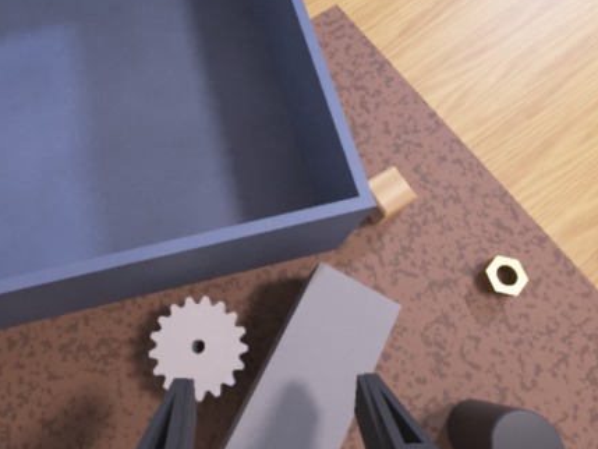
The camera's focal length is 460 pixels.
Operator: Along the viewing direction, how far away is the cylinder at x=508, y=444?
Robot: about 7 inches
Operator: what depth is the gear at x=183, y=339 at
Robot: about 7.4 inches
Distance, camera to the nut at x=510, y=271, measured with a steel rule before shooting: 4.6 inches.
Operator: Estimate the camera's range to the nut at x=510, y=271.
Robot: 4.6 inches
